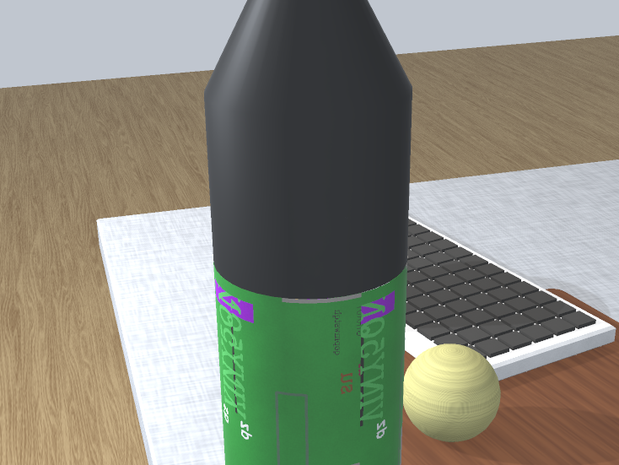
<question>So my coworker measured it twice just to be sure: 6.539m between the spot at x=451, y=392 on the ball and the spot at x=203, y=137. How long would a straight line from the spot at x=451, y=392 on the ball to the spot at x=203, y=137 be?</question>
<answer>You said it's 6.539m.</answer>
